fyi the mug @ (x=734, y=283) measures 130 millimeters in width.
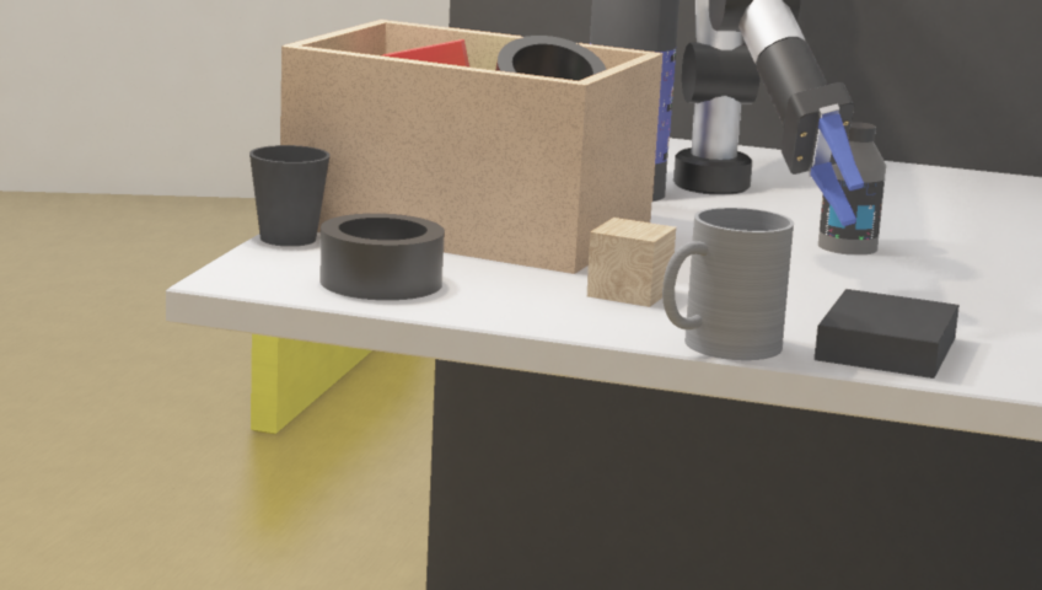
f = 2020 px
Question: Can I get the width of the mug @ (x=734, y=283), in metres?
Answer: 0.13 m.

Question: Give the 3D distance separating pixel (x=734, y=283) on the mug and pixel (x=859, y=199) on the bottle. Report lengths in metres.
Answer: About 0.47 m.

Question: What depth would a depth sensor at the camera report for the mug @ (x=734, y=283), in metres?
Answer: About 2.01 m.

